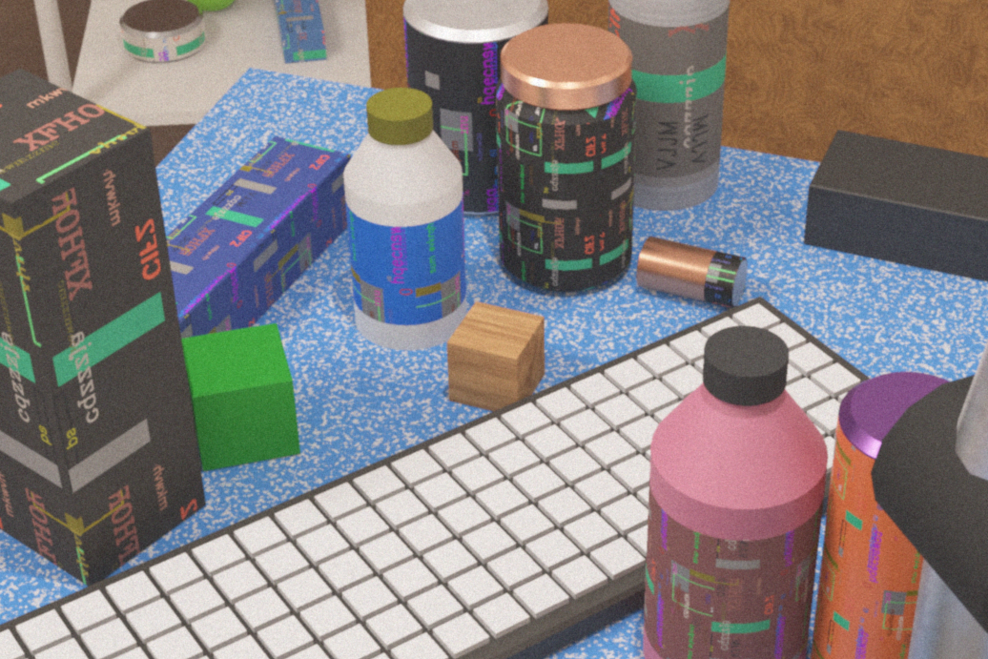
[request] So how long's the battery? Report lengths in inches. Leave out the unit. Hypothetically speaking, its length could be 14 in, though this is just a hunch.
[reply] 2.1
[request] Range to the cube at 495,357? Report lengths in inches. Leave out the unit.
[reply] 33.9
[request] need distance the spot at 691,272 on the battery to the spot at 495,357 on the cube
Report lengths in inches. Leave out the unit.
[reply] 5
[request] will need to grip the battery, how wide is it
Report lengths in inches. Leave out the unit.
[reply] 1
